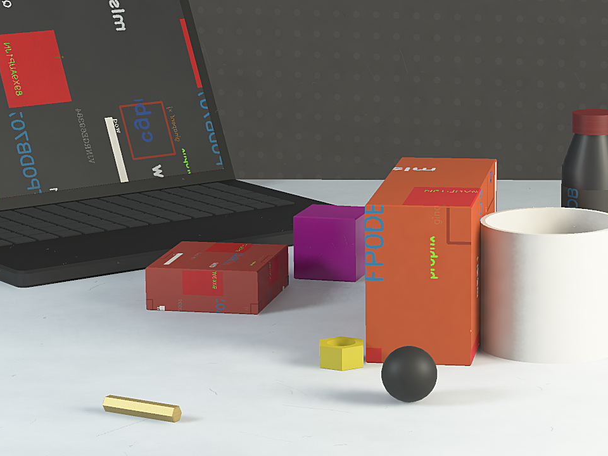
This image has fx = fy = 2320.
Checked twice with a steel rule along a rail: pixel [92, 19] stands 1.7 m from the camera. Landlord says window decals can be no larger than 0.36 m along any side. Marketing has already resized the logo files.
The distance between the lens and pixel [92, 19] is 1.7 m.
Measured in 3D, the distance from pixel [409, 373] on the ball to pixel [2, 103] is 0.58 m.
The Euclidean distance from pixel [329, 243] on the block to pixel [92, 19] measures 0.36 m.
